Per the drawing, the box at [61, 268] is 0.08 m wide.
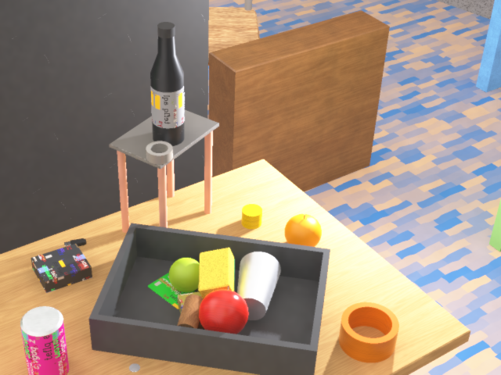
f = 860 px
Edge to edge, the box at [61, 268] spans 0.08 m.
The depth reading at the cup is 1.29 m.
